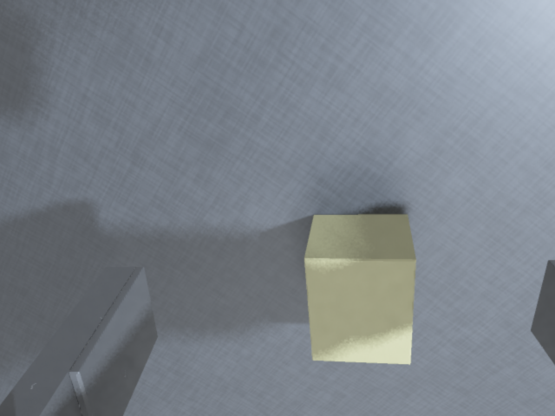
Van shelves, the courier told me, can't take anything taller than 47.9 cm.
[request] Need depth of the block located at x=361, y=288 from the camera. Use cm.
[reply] Roughly 15.9 cm
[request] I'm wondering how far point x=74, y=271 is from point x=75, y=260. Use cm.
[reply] Roughly 0.7 cm
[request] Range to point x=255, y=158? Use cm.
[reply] Roughly 18.1 cm
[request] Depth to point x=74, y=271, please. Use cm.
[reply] Roughly 22.7 cm
